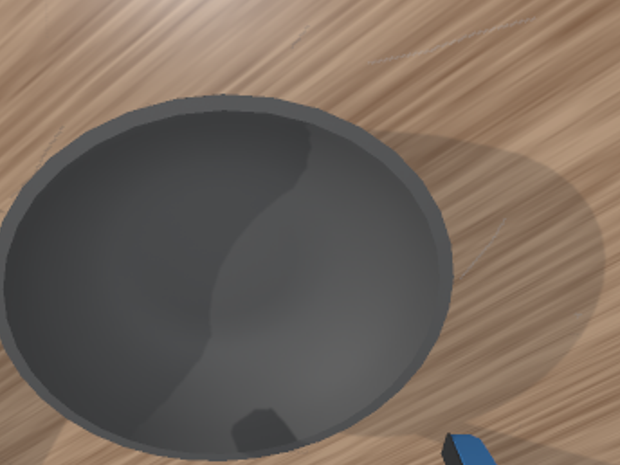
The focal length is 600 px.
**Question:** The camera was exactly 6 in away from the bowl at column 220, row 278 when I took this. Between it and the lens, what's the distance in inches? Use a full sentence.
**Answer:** Seen from the camera, the bowl at column 220, row 278 lies at a depth of 6 in.

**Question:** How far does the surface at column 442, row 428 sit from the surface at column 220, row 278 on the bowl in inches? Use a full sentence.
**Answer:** A straight line from the surface at column 220, row 278 on the bowl to the surface at column 442, row 428 would be 3.8 in long.

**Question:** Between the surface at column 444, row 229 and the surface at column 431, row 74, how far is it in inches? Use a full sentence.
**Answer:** The 3D distance between the surface at column 431, row 74 and the surface at column 444, row 229 comes to 1.4 in.

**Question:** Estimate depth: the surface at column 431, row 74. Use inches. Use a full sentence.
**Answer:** The distance from the camera to the surface at column 431, row 74 is 5.4 in.

